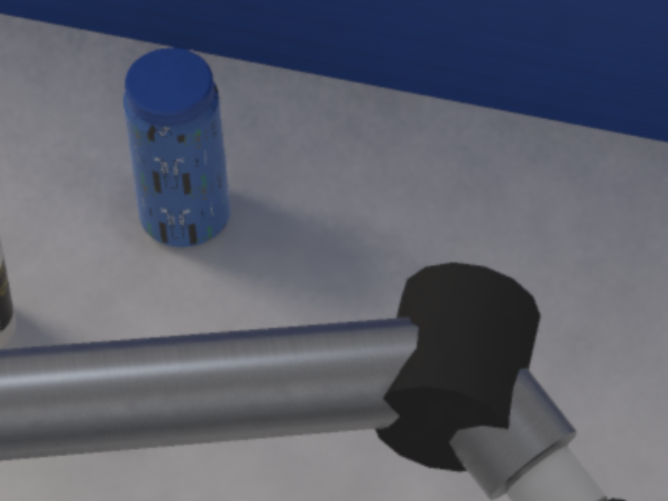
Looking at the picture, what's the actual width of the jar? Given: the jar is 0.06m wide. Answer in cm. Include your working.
True span = 6.0 cm, as given
There's nothing to calculate: the width is 6.0 cm.
